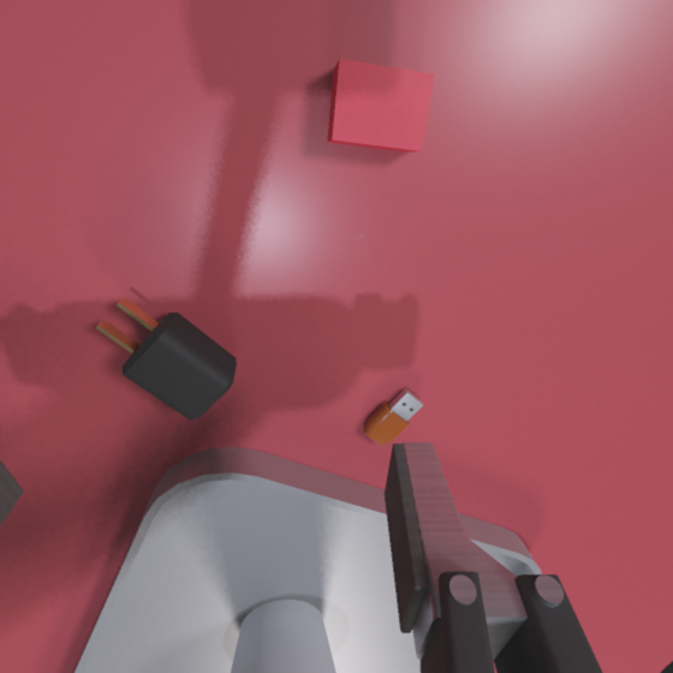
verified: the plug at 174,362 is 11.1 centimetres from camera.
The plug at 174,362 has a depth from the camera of 11.1 centimetres.
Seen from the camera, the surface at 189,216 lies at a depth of 11.4 centimetres.
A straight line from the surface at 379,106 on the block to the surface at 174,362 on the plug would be 8.6 centimetres long.
